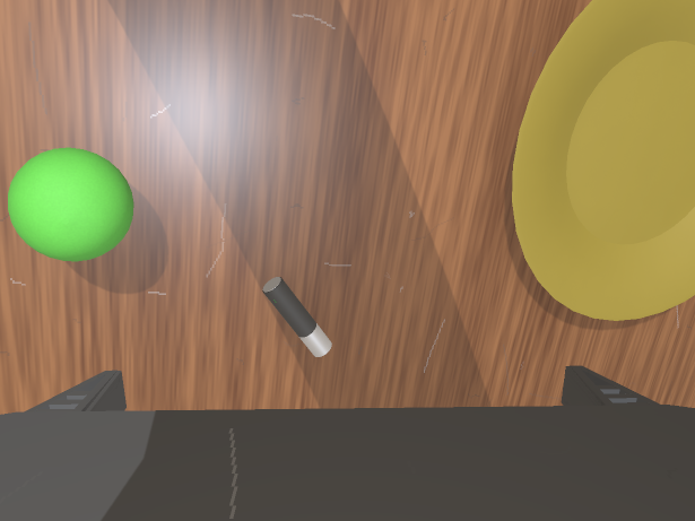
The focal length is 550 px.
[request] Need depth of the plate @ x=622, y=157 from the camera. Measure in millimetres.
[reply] 285 mm
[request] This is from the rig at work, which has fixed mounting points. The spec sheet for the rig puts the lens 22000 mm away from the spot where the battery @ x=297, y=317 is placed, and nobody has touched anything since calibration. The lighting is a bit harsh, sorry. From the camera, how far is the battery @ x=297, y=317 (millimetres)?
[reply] 22000 mm can't be right. It looks like about 251 mm.
